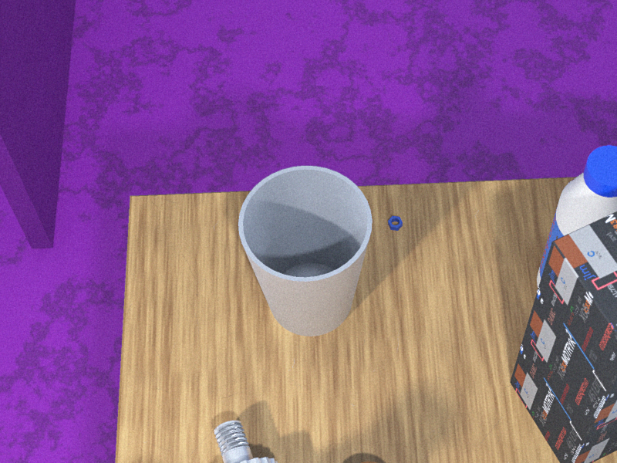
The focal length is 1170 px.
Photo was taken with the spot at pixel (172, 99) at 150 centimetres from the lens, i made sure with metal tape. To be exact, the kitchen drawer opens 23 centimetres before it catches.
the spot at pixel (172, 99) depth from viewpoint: 150 centimetres
